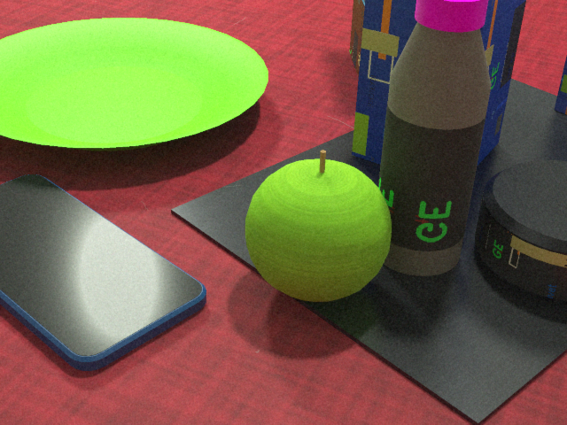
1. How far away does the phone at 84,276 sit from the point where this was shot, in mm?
It's roughly 393 mm from the lens.
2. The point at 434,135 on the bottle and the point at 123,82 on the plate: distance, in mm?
Somewhere around 284 mm.
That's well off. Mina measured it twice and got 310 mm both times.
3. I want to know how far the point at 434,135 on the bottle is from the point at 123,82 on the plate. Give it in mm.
It comes to 310 mm.
